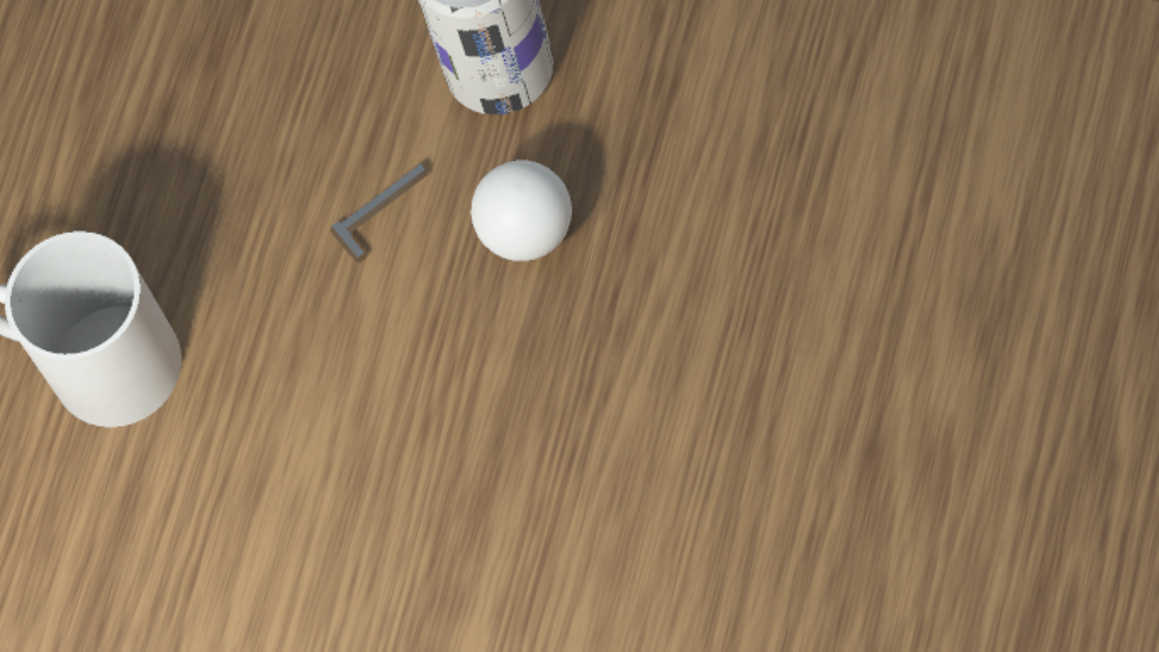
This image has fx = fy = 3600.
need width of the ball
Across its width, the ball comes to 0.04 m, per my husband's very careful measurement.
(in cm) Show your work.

True size ≈ 4.0 cm (your figure)
There's nothing to calculate: the width is 4.0 cm.
